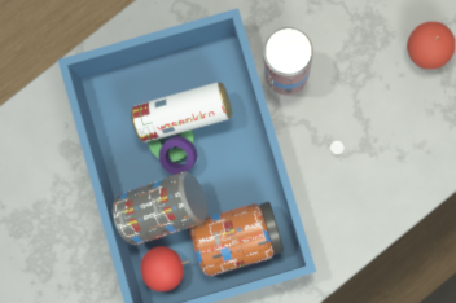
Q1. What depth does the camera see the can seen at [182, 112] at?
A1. The depth of the can seen at [182, 112] is 99.8 centimetres.

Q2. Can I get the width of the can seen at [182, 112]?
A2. Edge to edge, the can seen at [182, 112] spans 4.9 centimetres.

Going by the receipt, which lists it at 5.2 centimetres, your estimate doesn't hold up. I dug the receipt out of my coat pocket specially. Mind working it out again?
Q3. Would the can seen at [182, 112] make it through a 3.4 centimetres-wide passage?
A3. No.

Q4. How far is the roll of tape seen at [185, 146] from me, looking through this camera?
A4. The camera is separated from the roll of tape seen at [185, 146] by 107.3 centimetres.

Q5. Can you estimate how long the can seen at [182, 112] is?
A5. The span of the can seen at [182, 112] along its longest direction is 14.3 centimetres.

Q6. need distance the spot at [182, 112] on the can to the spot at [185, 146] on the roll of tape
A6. In the real scene, the spot at [182, 112] on the can and the spot at [185, 146] on the roll of tape are separated by 5.4 centimetres, point to point.

